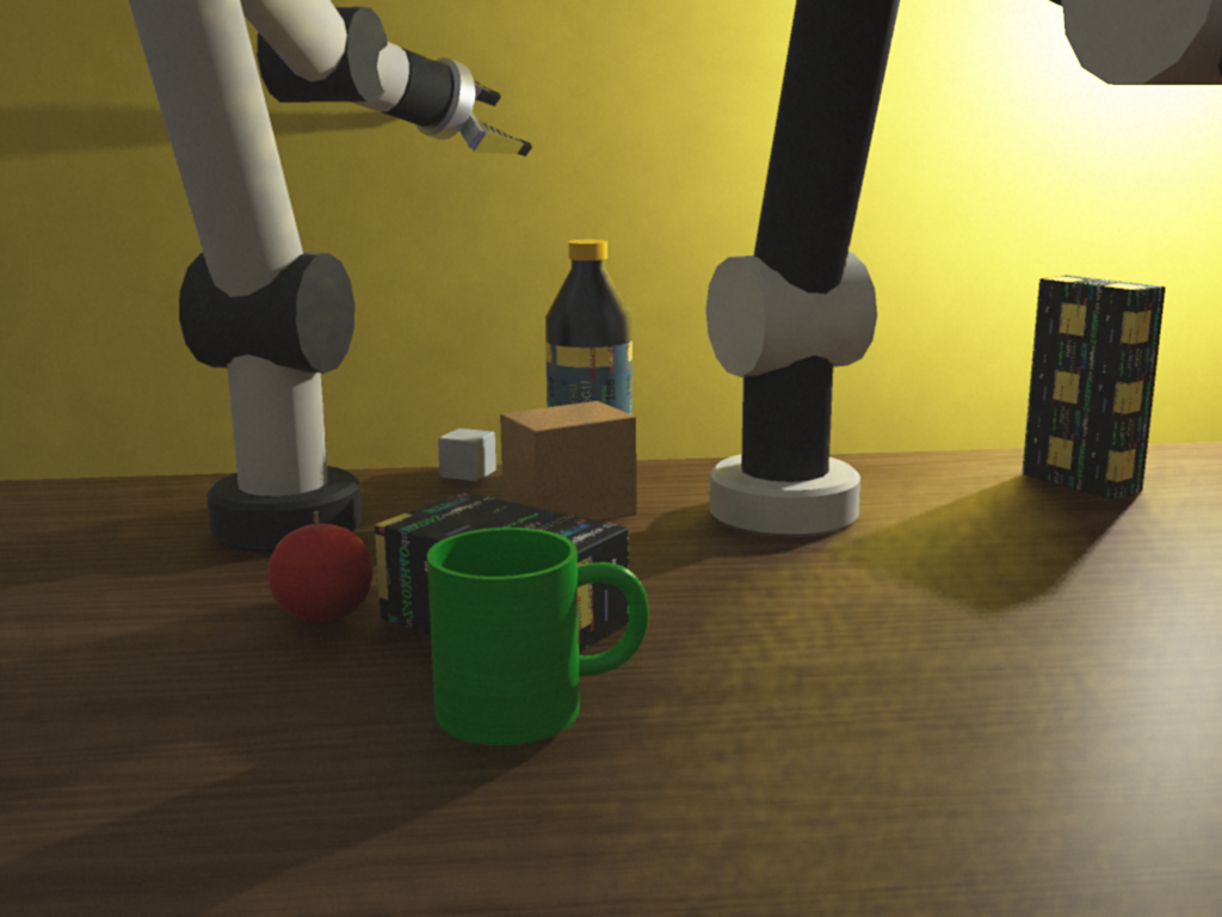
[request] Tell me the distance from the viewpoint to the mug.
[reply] Around 56.8 centimetres.
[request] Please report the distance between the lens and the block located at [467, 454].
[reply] Around 99.5 centimetres.
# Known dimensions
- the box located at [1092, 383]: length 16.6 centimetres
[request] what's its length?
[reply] 16.6 centimetres.
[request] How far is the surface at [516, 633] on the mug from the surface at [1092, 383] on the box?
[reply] Around 57.5 centimetres.
